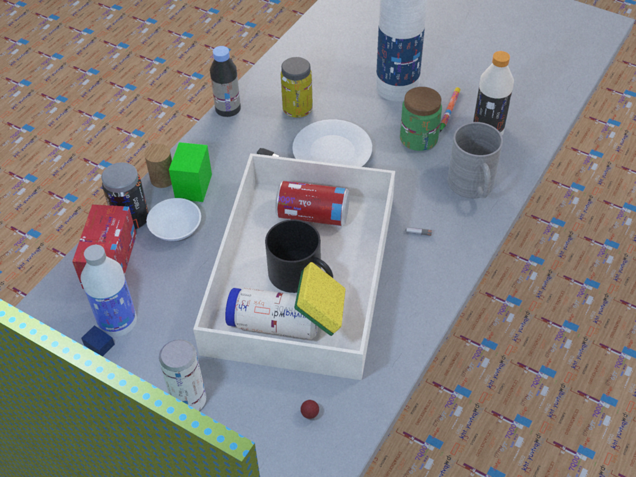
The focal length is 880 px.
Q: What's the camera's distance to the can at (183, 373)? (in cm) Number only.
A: 123
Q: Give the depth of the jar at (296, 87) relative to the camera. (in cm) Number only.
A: 167
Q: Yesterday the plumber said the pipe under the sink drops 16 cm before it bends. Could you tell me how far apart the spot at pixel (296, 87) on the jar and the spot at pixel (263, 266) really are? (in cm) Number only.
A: 38
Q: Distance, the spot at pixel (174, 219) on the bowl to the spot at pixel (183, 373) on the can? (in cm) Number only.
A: 41
